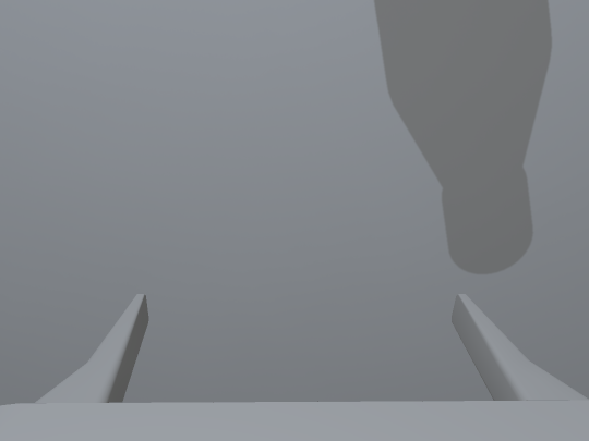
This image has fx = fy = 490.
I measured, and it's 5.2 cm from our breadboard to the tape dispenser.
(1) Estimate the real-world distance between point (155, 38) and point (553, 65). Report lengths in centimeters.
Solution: 17.6
